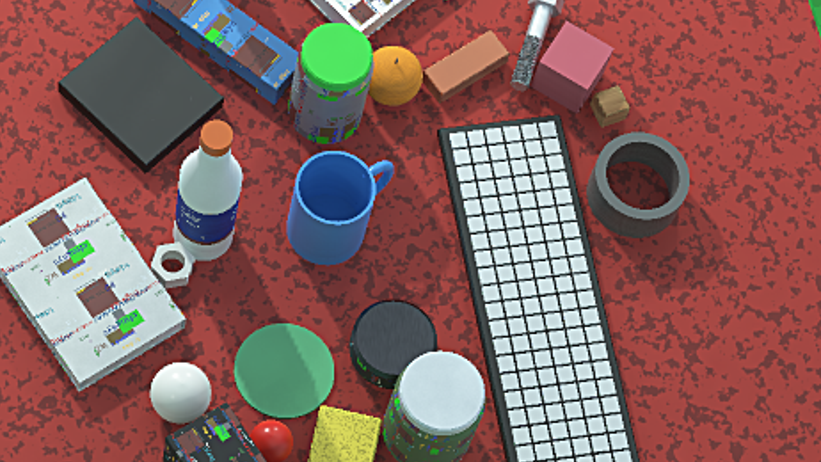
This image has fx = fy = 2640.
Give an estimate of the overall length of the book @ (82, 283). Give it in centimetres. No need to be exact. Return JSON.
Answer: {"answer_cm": 19}
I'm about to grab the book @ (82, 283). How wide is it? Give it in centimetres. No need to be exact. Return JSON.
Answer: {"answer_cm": 13}
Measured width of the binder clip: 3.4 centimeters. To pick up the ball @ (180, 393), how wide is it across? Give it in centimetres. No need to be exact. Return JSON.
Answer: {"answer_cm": 6}
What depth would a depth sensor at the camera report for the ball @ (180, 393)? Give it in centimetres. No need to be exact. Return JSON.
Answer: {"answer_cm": 253}
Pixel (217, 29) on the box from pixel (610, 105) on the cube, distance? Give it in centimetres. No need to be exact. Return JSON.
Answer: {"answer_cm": 41}
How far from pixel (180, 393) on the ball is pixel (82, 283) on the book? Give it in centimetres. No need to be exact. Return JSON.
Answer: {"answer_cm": 16}
